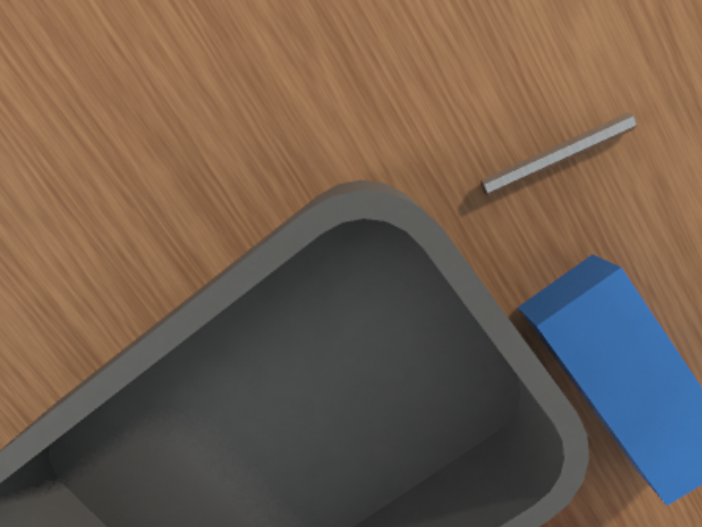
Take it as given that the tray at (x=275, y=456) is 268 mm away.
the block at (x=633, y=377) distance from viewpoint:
234 mm
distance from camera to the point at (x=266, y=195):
248 mm
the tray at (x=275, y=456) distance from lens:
268 mm
